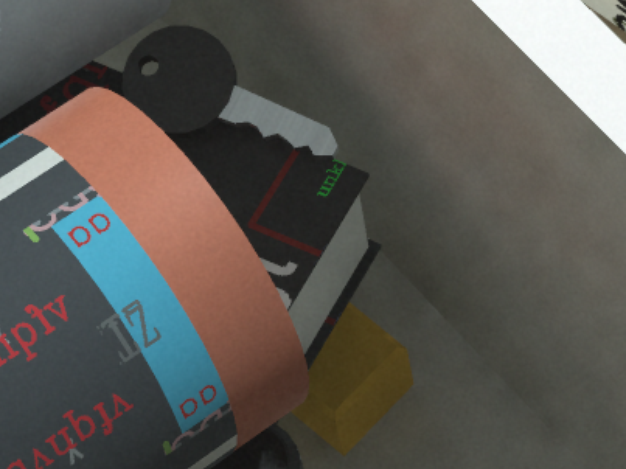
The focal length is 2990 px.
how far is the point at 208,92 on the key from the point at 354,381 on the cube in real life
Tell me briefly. Roughly 7.9 cm.
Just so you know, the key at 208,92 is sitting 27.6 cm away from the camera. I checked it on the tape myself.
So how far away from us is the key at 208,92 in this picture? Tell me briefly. 27.6 cm.
